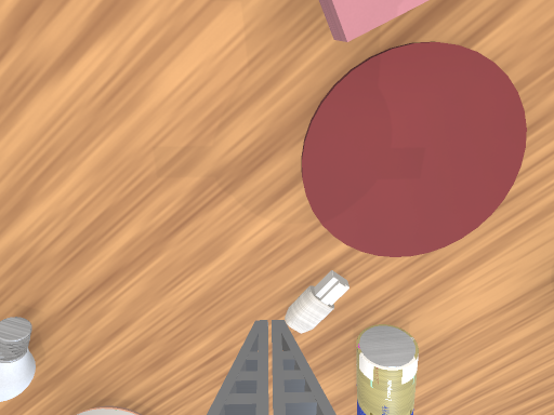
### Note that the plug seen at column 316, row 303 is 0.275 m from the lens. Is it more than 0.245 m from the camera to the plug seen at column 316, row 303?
yes

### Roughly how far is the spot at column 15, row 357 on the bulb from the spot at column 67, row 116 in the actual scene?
It comes to 0.183 m.

